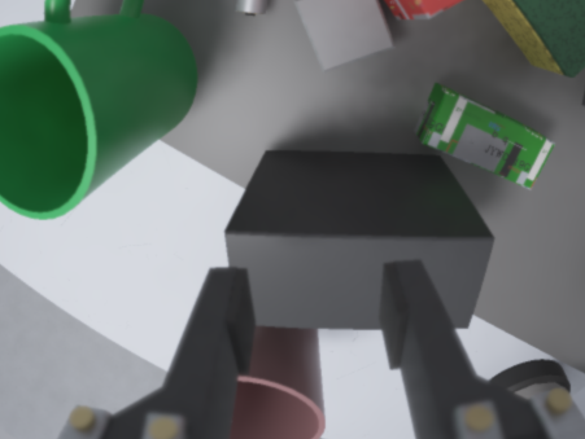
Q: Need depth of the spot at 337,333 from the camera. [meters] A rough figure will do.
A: The scene depth at the spot at 337,333 is 0.27 m.
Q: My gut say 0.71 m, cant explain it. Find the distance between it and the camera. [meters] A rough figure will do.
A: Measured from the camera, the spot at 337,333 is 0.27 m away.
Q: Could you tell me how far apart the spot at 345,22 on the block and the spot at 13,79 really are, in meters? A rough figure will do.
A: From the spot at 345,22 on the block to the spot at 13,79 it is 0.15 m.
